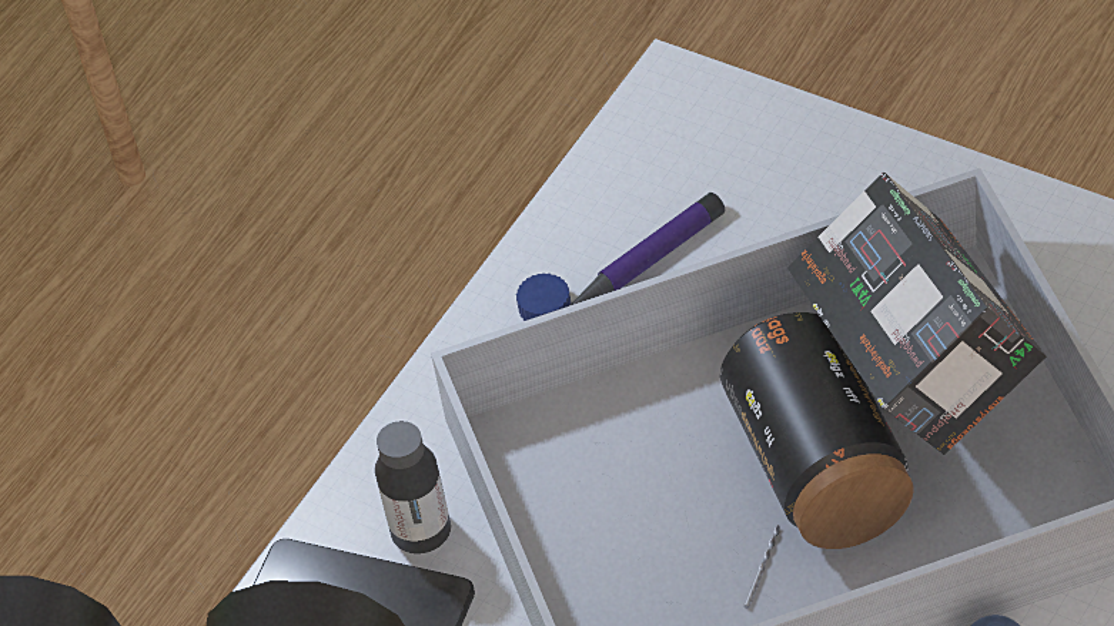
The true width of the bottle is 0.04 metres.
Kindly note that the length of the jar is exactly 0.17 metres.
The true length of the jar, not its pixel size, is 0.17 metres.
